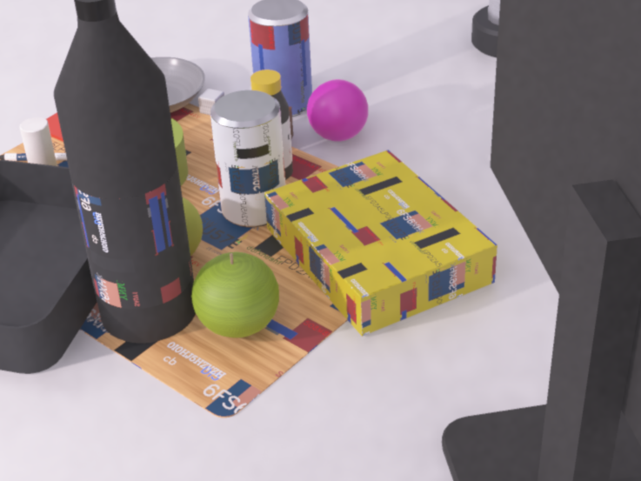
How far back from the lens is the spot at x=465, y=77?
Seen from the camera, the spot at x=465, y=77 lies at a depth of 1.32 metres.
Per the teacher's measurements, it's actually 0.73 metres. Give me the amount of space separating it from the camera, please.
The camera sees the spot at x=465, y=77 at a depth of 0.73 metres.
